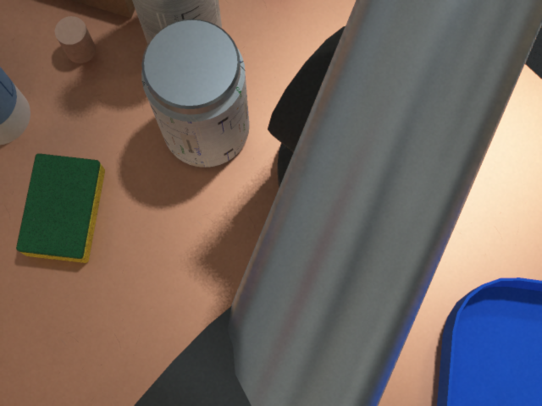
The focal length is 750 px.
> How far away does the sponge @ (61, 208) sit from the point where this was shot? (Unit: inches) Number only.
26.3
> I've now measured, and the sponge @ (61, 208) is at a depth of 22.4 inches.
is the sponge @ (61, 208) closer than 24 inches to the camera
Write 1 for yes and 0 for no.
1
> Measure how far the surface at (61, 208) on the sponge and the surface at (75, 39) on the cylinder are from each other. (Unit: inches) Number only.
5.3
